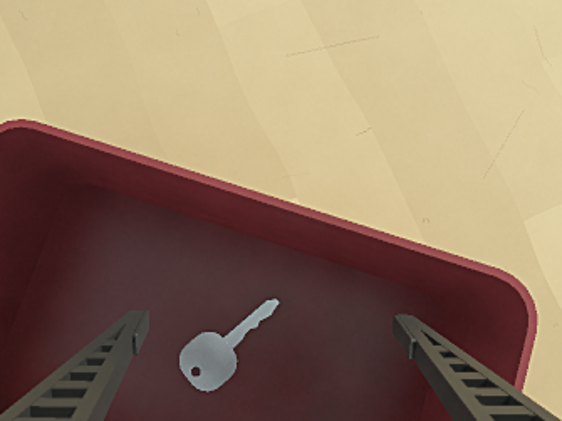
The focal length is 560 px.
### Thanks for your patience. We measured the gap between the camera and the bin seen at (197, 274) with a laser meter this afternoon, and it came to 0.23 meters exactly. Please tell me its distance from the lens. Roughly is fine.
0.23 meters

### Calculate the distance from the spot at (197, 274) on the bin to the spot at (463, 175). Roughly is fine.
About 0.12 meters

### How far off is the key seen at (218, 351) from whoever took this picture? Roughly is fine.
About 0.22 meters

